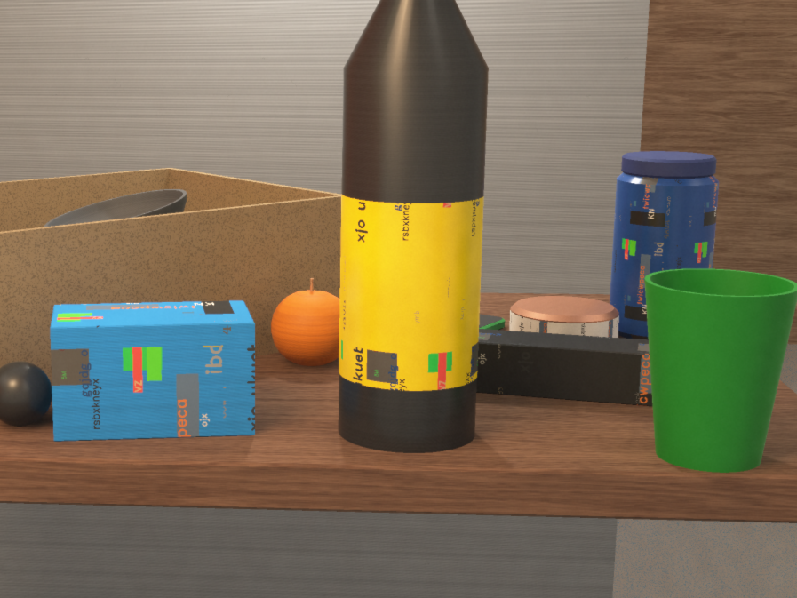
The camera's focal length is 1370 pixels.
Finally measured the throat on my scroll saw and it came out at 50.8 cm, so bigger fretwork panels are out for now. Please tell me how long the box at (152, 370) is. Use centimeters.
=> 12.8 cm
